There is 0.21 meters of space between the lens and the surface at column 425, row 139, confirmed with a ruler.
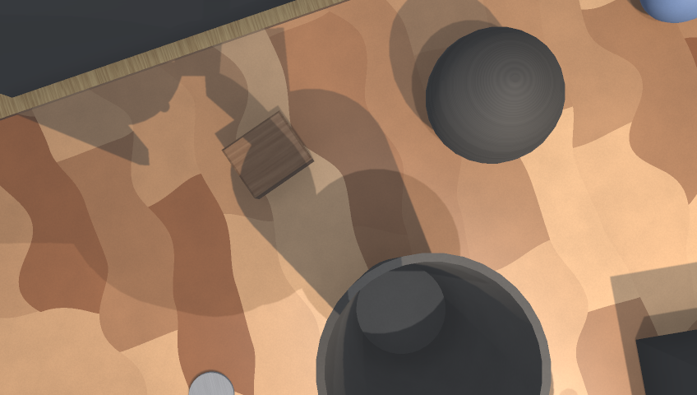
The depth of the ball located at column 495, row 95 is 0.161 meters.
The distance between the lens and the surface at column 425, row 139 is 0.21 meters.
